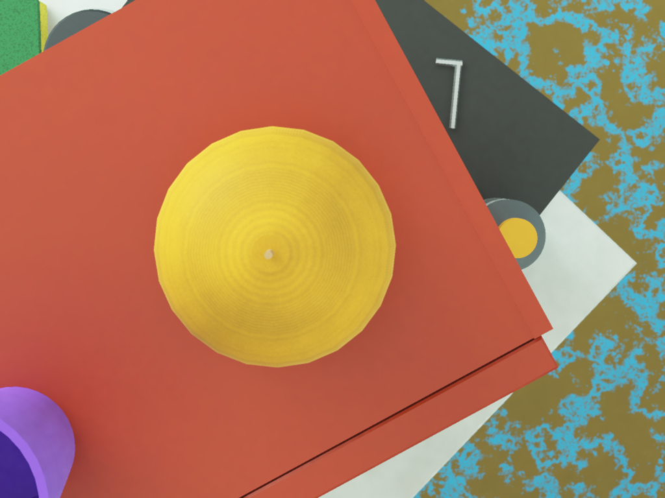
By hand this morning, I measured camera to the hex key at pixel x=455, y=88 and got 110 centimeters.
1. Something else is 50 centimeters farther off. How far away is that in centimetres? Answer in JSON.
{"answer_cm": 160}
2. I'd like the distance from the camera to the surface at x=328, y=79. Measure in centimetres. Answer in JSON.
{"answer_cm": 49}
